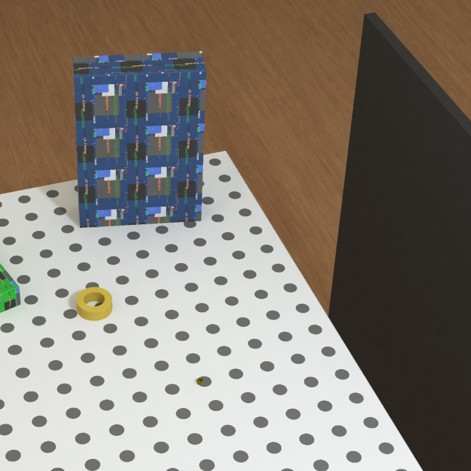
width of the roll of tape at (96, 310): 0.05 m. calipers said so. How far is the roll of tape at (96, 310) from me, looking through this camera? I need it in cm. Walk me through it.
True size = 5.0 cm (given)
Edges: (76, 303), (111, 303)
Size in pixels = 111 - 76 = 35 px
Focal length ≈ 1320 px
Distance = focal length * true size / size in pixels = 1320 * 5.0 / 35 = 188.6 cm
